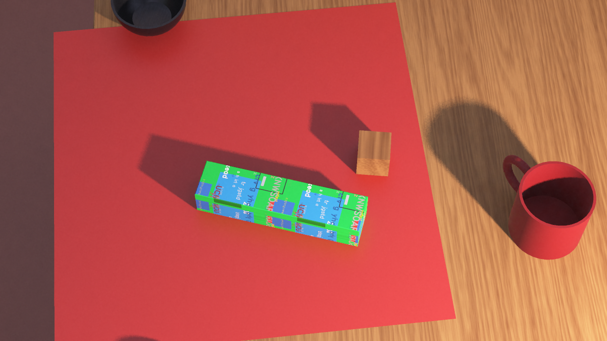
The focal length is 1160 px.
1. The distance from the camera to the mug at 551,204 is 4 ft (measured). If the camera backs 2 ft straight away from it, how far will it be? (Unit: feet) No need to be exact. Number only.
6
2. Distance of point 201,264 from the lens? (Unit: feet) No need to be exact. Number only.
4
